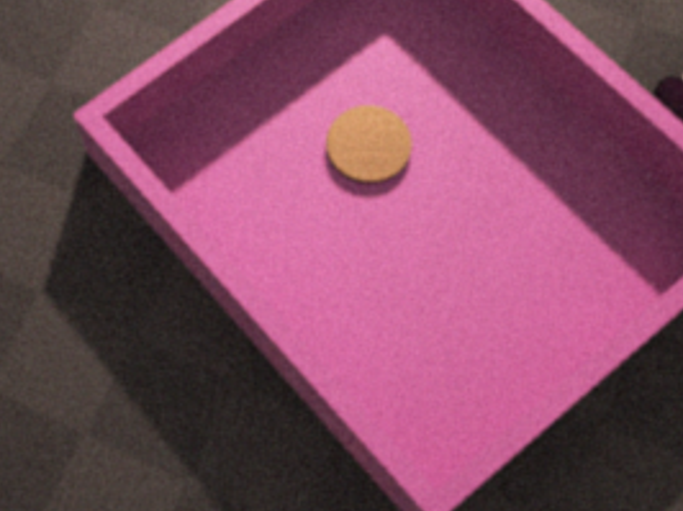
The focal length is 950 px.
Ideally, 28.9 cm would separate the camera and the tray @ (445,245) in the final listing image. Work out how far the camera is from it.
About 25.8 cm

